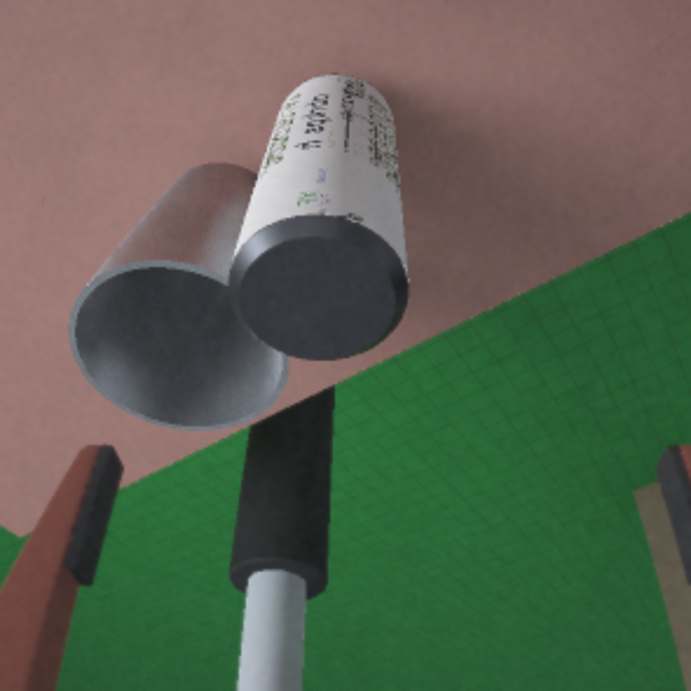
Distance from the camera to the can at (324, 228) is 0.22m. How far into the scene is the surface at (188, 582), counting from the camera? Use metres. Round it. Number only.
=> 2.55
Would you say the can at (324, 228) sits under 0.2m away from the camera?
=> no
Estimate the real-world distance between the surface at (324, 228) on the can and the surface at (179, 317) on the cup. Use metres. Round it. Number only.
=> 0.21
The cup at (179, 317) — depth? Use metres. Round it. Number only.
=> 0.4
